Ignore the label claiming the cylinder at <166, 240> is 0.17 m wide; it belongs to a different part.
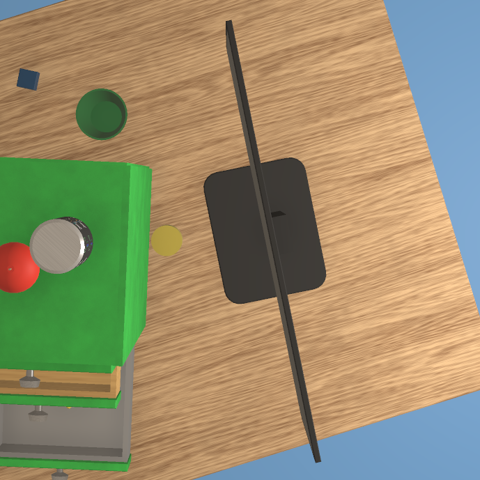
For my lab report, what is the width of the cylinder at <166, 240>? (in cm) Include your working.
Distance ≈ 238.9 cm
Edges: (155, 251), (177, 229)
Span in pixels = √((177 - 155)² + (251 - 229)²) = 31 px
Focal length ≈ 1480 px
True span = distance × span in pixels / focal length = 238.9 × 31 / 1480 = 5.0 cm
